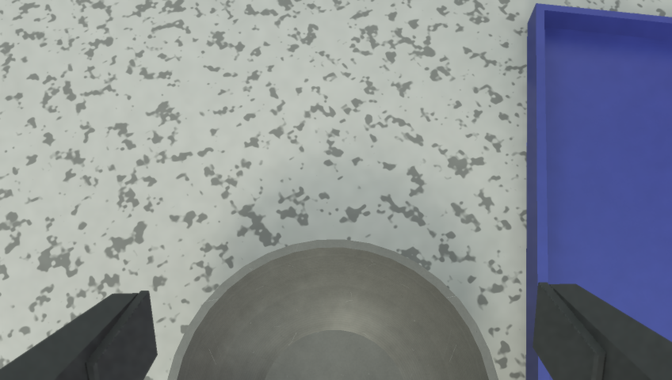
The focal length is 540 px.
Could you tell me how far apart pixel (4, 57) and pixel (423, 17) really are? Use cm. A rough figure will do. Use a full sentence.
Pixel (4, 57) and pixel (423, 17) are 22 centimeters apart.
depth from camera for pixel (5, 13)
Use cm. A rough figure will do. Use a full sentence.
The z-distance from the camera to pixel (5, 13) is 29 centimeters.
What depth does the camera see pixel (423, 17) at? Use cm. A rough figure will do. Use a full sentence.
The range from the camera to pixel (423, 17) is 29 centimeters.
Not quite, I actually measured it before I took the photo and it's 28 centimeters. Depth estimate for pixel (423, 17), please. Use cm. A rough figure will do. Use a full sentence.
The depth at pixel (423, 17) is 28 centimeters.
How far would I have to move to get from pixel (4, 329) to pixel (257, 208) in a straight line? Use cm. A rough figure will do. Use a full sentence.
A string stretched from pixel (4, 329) to pixel (257, 208) would measure 11 centimeters.
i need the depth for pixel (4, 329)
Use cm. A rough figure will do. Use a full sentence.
Pixel (4, 329) sits 21 centimeters from the camera.
